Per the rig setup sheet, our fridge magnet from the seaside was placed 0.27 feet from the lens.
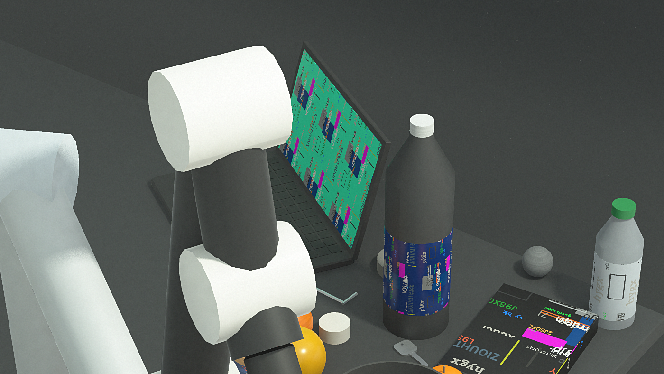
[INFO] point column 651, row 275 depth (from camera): 8.4 feet
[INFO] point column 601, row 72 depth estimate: 8 feet
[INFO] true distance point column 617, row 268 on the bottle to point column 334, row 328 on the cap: 1.2 feet
